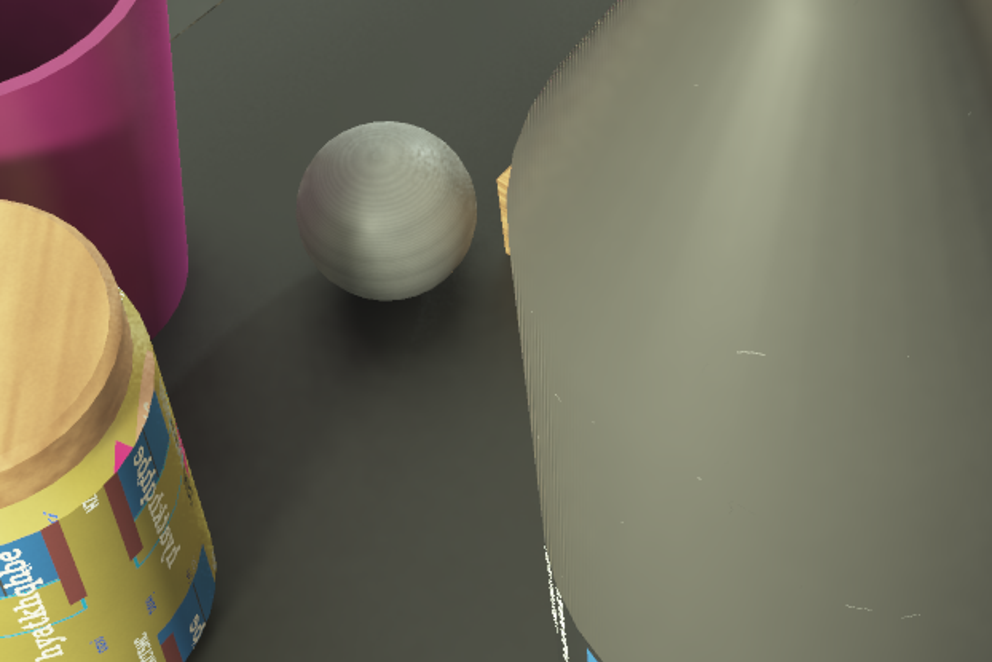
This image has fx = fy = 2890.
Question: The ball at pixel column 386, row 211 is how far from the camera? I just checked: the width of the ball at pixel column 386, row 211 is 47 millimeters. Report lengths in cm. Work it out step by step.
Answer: True size ~ 4.7 cm (your figure)
Edge pixels: (297, 211), (476, 211)
Apparent size = 476 - 297 = 179 px
Distance from the camera = focal length * true size / apparent size = 2890 * 4.7 / 179 = 75.9 cm
